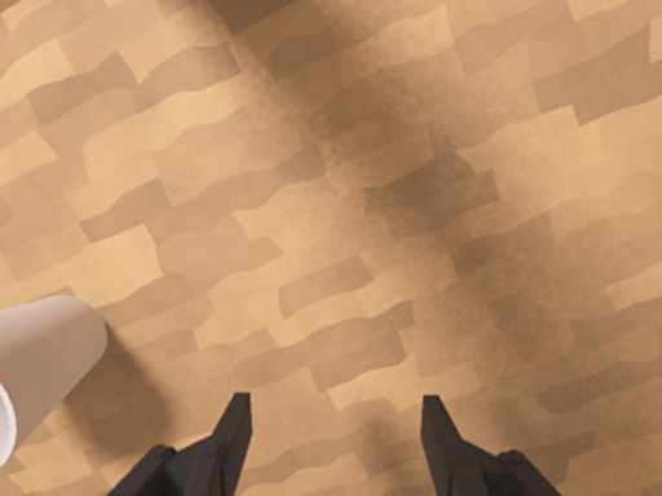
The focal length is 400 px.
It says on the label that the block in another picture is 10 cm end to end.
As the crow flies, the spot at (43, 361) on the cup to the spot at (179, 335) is 7.5 cm.
